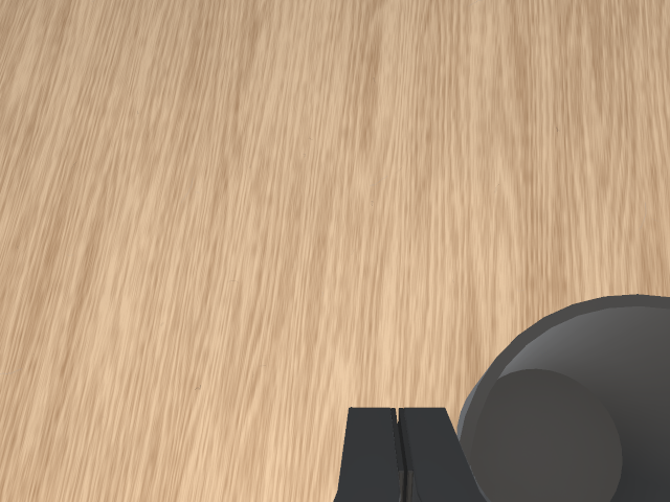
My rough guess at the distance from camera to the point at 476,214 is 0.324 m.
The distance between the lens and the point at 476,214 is 0.208 m.
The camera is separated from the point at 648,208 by 0.202 m.
